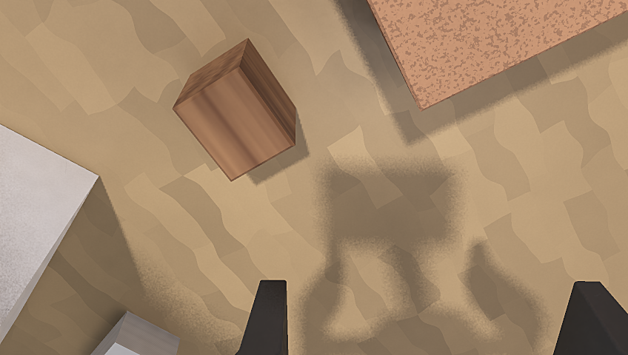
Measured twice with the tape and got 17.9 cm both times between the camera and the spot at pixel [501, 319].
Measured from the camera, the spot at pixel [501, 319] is 17.9 cm away.
